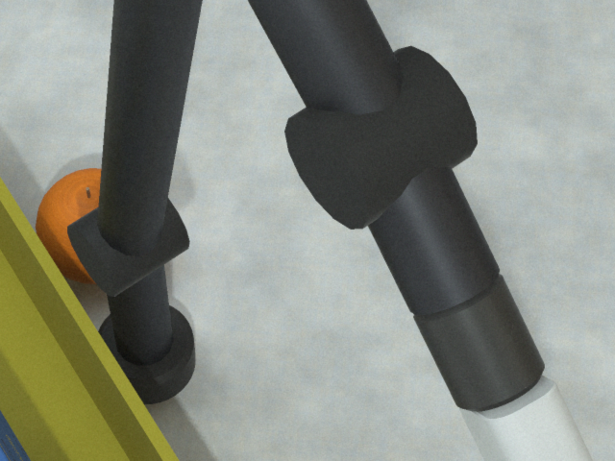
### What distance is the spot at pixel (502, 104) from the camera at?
125.6 cm

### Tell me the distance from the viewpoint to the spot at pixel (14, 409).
110.6 cm

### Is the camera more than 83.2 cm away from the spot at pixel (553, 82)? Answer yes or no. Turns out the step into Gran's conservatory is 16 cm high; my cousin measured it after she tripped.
yes

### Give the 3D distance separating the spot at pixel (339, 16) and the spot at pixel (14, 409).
59.1 cm

